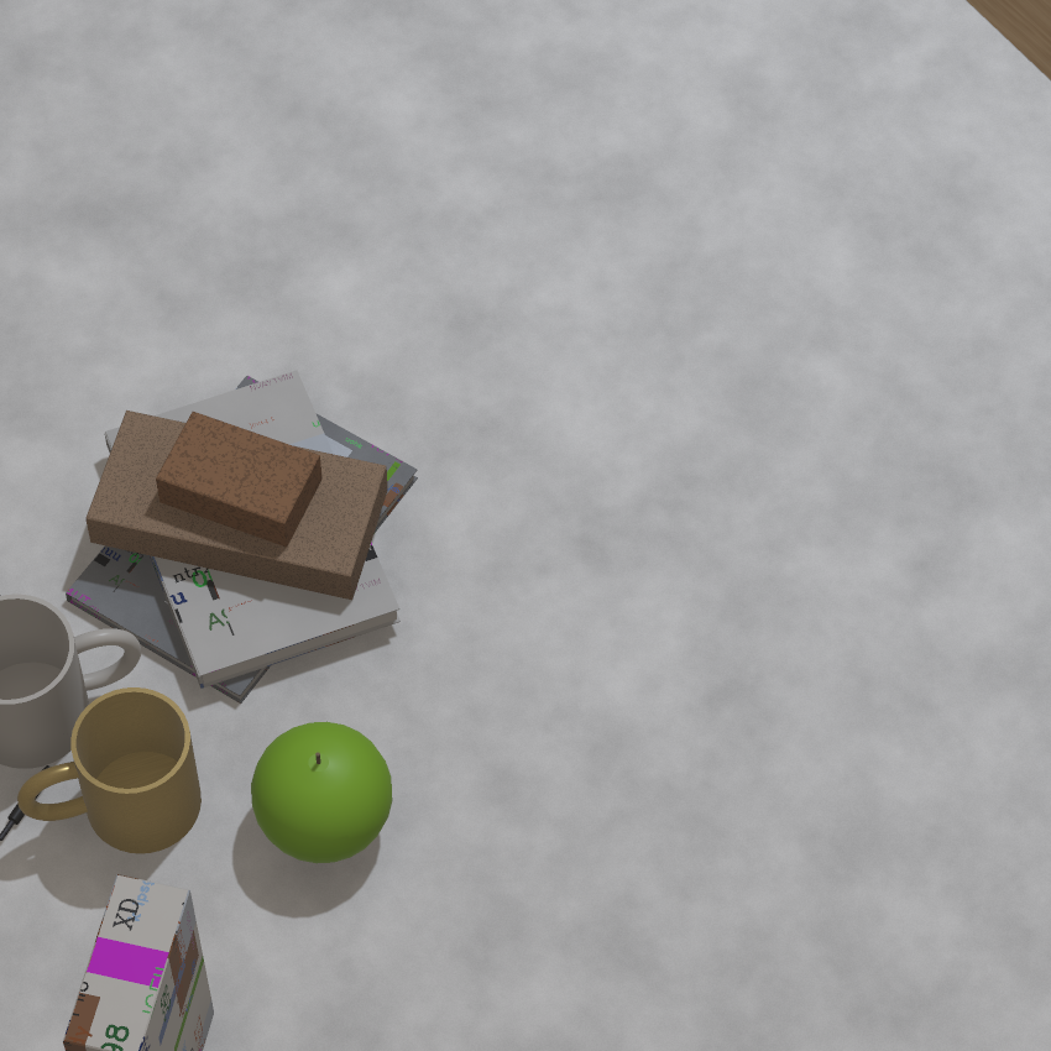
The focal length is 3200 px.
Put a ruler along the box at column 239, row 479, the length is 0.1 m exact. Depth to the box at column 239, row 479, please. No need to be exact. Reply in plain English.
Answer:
The camera is 2.1 m from the box at column 239, row 479.
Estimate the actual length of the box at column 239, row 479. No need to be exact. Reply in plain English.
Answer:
The stated value is 0.1 m.
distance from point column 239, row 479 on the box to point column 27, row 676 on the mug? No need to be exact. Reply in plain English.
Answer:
I get 0.2 m.
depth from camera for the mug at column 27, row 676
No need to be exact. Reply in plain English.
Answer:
2.2 m.
